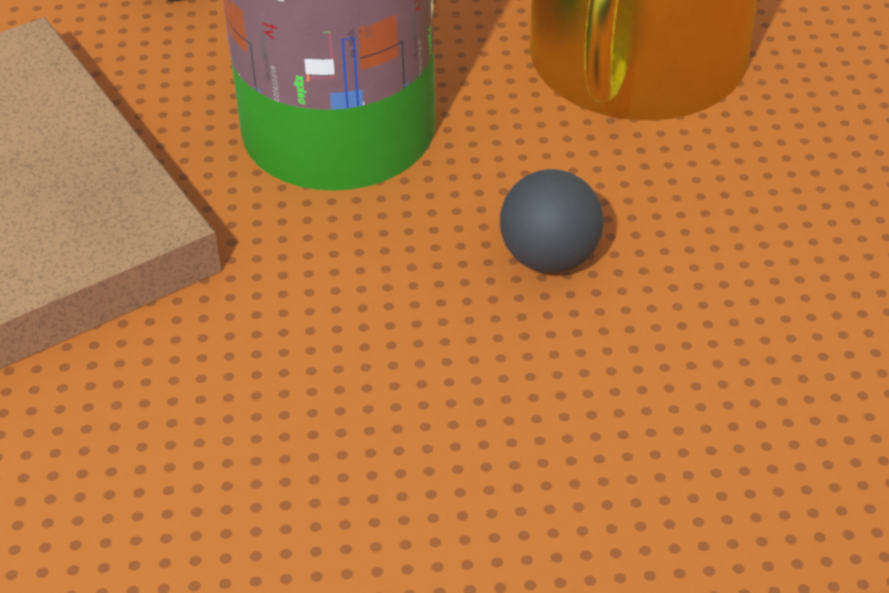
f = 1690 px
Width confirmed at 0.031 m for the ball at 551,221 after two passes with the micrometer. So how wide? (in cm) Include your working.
Physical span = 3.1 cm (given)
No estimate is needed, so the answer is 3.1 cm.
